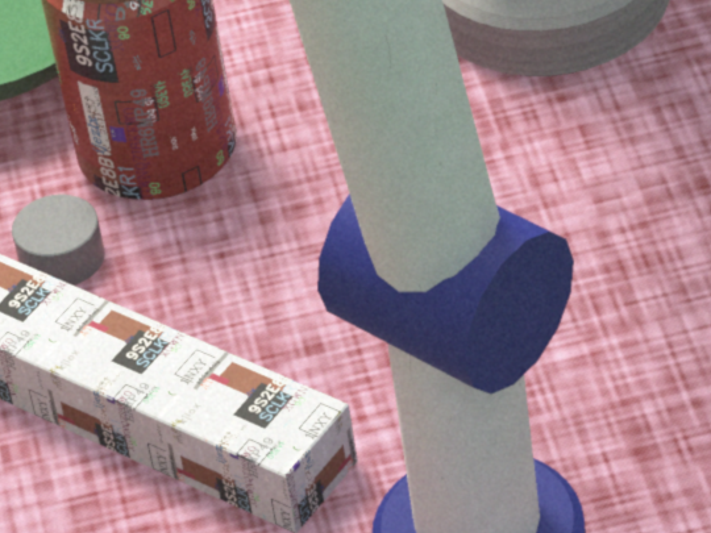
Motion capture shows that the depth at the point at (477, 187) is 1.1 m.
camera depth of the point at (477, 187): 1.1 m
